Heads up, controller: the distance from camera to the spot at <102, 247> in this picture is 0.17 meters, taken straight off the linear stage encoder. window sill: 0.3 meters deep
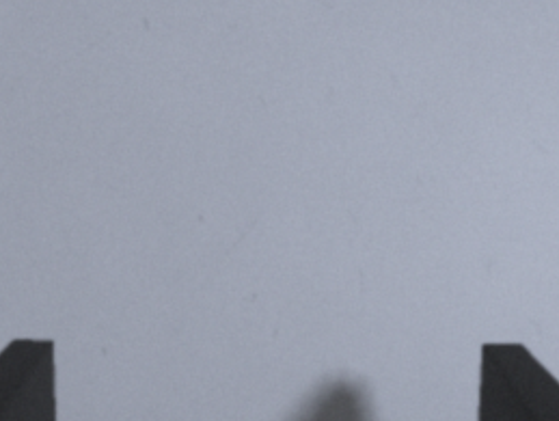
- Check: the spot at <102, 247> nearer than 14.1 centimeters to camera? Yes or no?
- no
